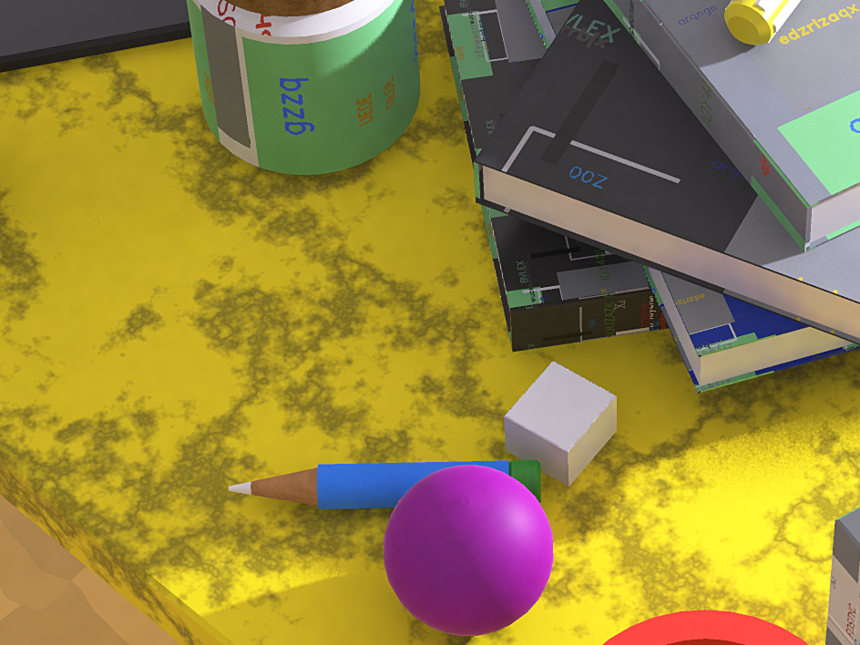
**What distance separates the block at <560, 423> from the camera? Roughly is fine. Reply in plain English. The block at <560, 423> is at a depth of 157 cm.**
You said it's 157 cm.

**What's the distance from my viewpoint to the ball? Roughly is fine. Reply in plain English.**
Depth: 148 cm.

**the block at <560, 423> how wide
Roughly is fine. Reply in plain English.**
4 cm wide.

